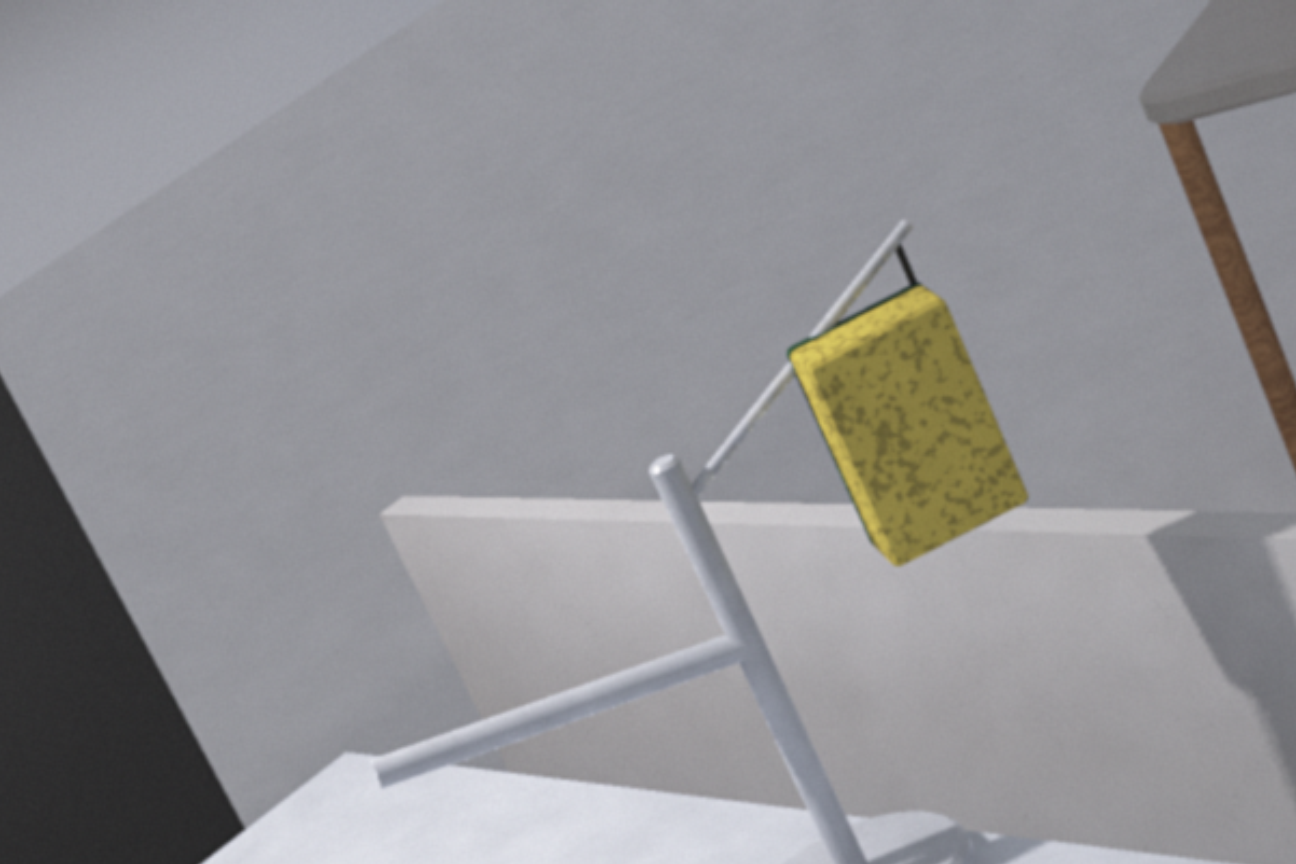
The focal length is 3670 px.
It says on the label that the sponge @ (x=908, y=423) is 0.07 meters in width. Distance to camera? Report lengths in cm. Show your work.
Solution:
True span = 7.0 cm (as stated)
Endpoints: (832, 458), (982, 391)
Span in the image = sqrt((982 - 832)**2 + (458 - 391)**2) = 164 px
Distance from the camera = focal length * true span / span in the image = 3670 * 7.0 / 164 = 156.6 cm
